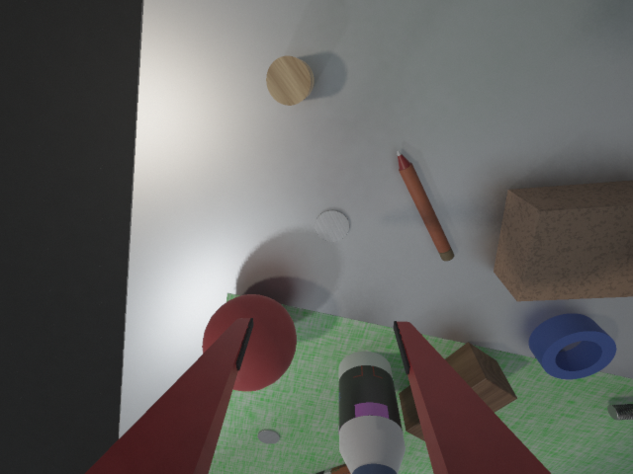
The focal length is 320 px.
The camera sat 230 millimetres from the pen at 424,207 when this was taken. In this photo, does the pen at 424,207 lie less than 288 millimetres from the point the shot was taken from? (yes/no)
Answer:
Yes
